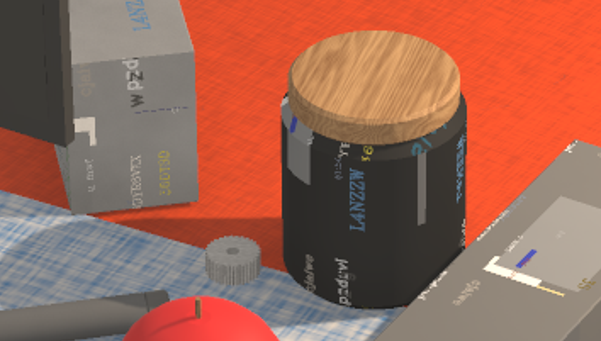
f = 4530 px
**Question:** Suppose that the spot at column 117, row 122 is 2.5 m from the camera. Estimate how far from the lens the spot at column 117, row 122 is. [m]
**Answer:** 2.5 m

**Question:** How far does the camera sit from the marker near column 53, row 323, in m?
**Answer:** about 2.4 m

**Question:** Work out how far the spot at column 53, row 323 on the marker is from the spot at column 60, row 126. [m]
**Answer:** about 0.1 m

